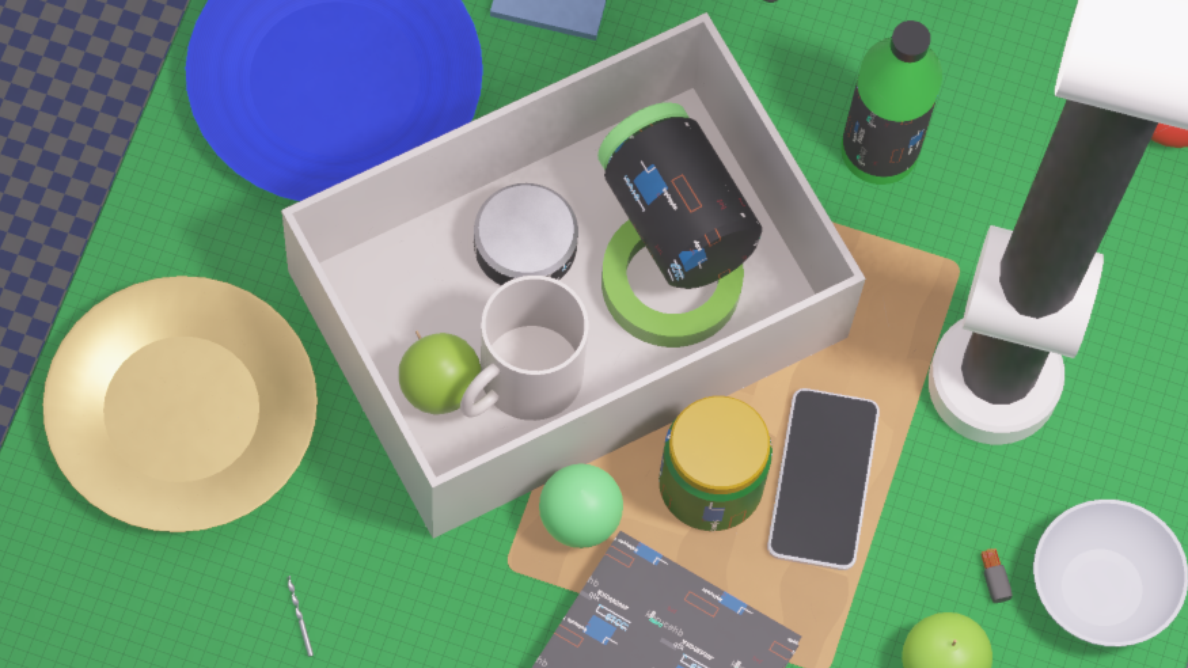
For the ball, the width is 0.06 m.
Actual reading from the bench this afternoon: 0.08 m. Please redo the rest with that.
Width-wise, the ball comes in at 0.08 m.
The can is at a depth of 3.36 m.
